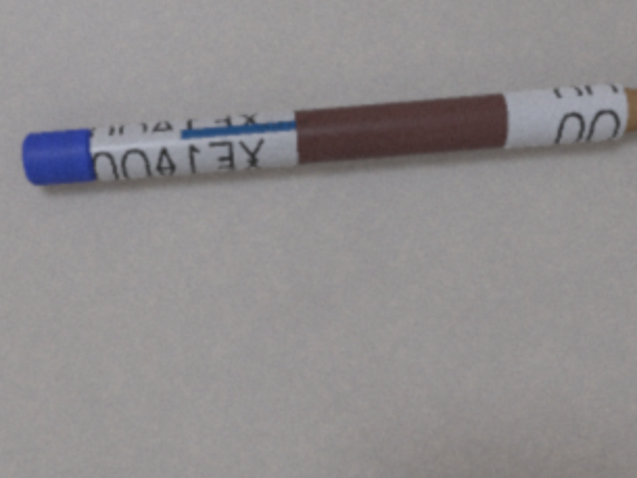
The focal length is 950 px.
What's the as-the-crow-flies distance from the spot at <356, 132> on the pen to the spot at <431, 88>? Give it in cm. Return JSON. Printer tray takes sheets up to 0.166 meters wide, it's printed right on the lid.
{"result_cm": 2}
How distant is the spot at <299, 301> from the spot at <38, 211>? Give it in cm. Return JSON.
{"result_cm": 5.5}
